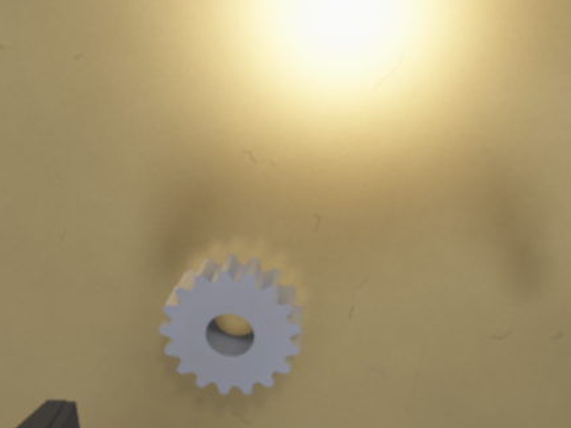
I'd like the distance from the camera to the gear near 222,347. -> about 143 mm
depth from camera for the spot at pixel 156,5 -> about 125 mm
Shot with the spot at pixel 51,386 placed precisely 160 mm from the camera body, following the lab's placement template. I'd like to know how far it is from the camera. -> 160 mm
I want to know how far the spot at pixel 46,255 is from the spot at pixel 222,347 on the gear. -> about 42 mm
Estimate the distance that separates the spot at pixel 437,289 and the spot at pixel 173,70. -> about 69 mm
